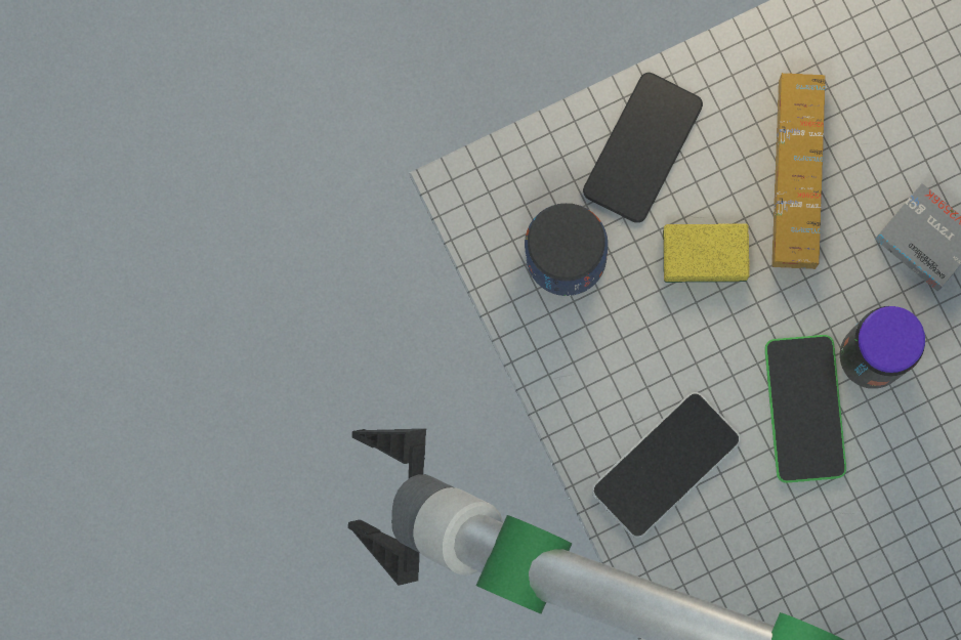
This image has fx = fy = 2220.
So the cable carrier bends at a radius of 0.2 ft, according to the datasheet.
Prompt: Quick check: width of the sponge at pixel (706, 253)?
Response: around 0.2 ft

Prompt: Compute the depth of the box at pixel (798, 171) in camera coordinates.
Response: around 7.5 ft

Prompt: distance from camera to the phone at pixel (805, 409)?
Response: around 7.5 ft

